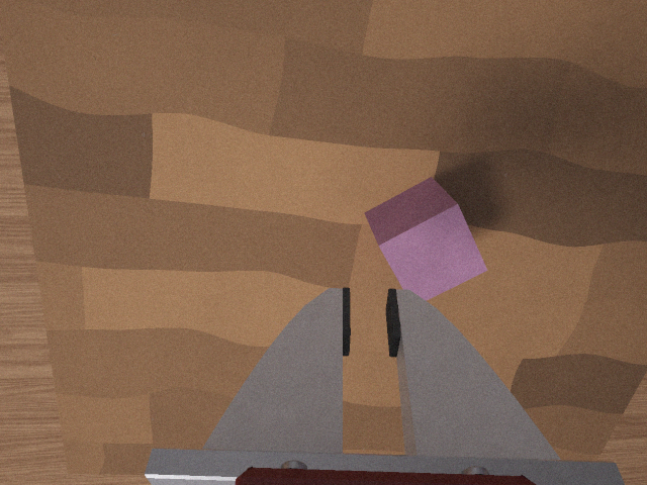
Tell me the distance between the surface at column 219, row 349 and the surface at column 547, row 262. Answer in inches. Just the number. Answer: 8.1
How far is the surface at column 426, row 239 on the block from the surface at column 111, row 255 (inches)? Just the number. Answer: 6.5
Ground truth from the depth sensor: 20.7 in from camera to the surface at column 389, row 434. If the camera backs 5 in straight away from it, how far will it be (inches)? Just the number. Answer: 25.7
